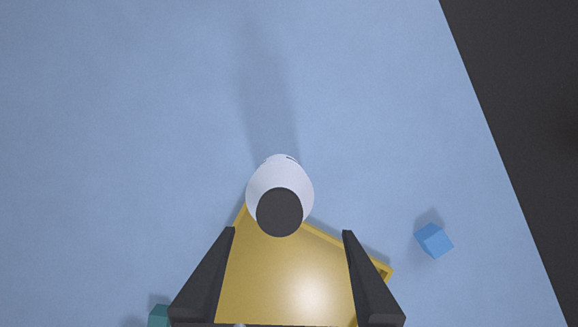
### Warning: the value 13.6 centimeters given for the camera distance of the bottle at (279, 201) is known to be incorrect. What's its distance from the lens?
17.5 centimeters.

